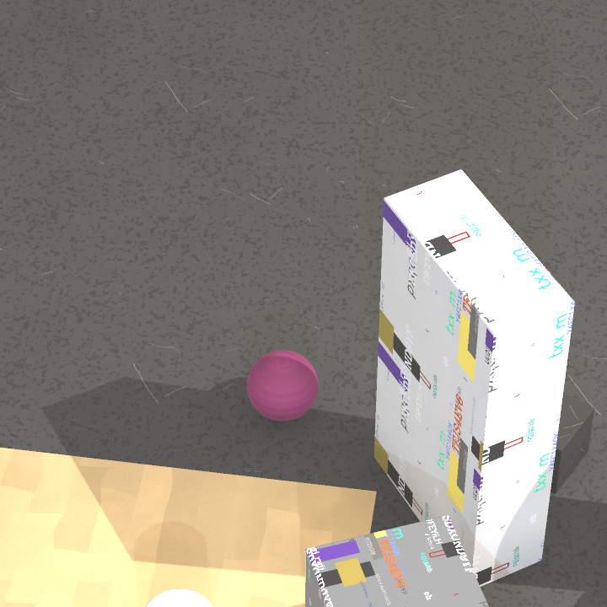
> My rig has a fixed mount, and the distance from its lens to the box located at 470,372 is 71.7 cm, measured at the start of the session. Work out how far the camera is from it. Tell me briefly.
From what you told me, 71.7 cm.
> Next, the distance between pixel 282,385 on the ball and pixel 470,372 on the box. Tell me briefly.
Straight line: 12.1 cm.
